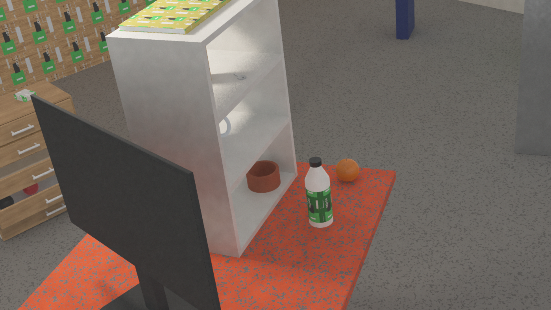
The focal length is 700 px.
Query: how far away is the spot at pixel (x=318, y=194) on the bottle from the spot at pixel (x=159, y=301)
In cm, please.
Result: approx 46 centimeters
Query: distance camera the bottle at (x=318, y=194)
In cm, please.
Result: Close to 172 centimeters.
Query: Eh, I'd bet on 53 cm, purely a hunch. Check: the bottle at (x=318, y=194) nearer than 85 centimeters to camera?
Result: No.
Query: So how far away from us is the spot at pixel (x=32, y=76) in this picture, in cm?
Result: Approximately 471 centimeters.
